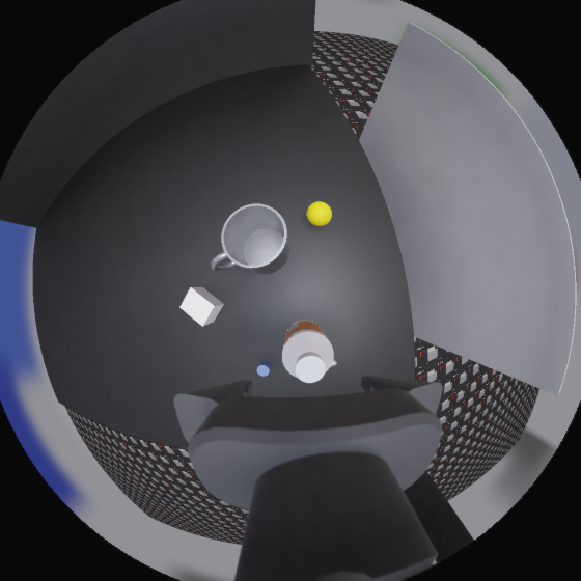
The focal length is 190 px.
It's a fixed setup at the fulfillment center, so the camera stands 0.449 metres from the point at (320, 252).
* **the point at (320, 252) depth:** 0.449 metres
